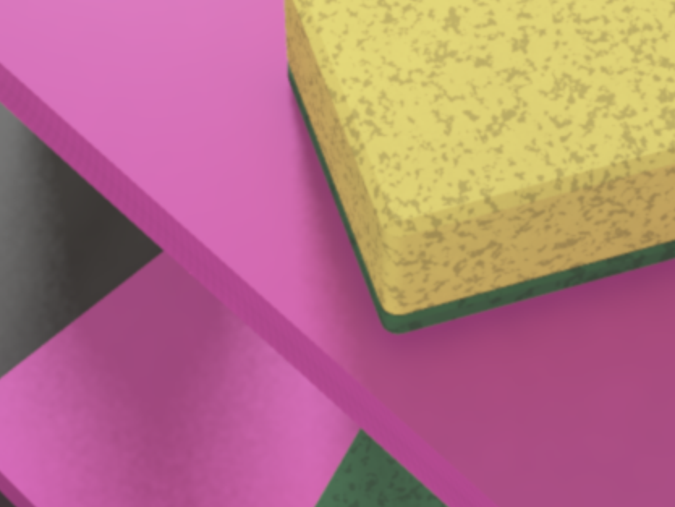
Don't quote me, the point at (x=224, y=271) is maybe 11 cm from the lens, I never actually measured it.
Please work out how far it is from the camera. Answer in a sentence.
The camera is separated from the point at (x=224, y=271) by 46.2 cm.
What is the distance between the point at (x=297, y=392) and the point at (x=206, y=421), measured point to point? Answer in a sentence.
The segment joining the point at (x=297, y=392) and the point at (x=206, y=421) has a length of 2.8 cm.
